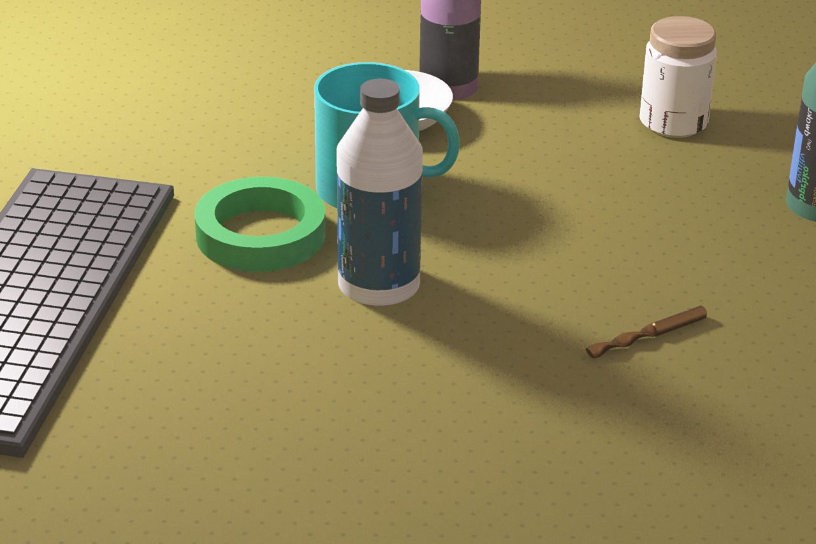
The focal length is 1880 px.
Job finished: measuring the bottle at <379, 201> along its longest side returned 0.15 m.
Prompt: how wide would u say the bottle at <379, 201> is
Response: Approximately 0.05 m

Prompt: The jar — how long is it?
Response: Approximately 0.09 m

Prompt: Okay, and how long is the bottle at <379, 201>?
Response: 0.15 m

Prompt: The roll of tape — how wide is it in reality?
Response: Approximately 0.09 m

